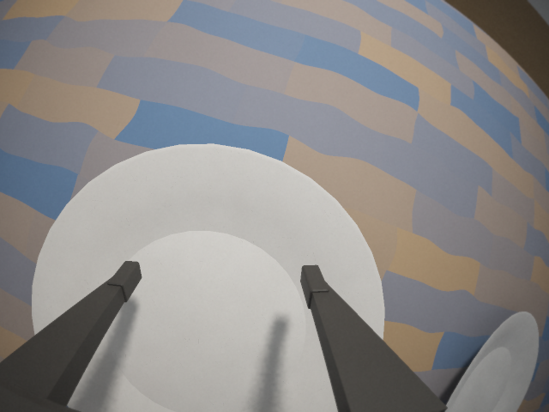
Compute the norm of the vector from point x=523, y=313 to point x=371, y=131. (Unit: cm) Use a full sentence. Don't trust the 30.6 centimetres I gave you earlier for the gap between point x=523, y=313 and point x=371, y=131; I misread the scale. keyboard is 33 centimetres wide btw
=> Measured in 3D, the distance from point x=523, y=313 to point x=371, y=131 is 27.1 centimetres.
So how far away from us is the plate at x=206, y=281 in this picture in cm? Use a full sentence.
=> The camera depth at the plate at x=206, y=281 is 16.6 centimetres.
